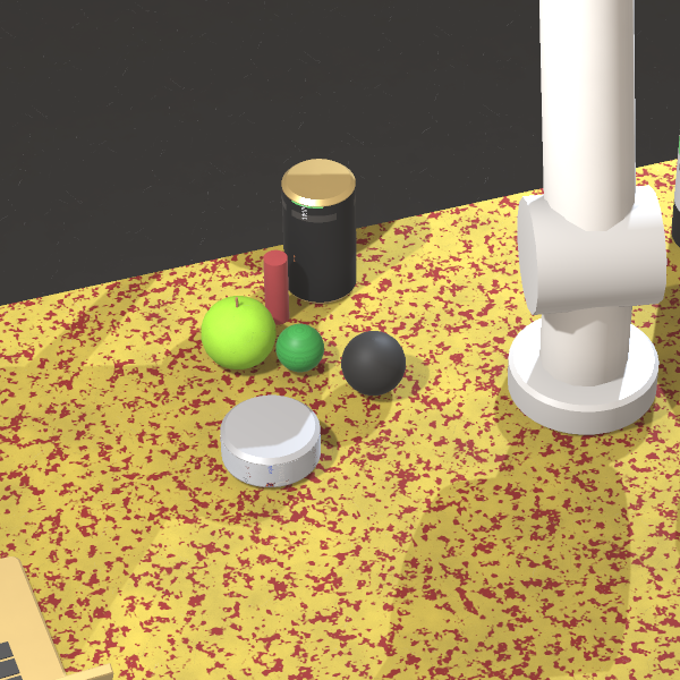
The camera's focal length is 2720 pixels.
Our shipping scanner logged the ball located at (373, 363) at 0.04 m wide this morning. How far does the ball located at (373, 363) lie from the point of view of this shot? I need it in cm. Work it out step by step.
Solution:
Actual size ≈ 4.0 cm (your figure)
Endpoints: (341, 363), (405, 363)
Apparent size = 405 - 341 = 64 px
Distance = focal length · actual size / apparent size = 2720 · 4.0 / 64 = 170.0 cm
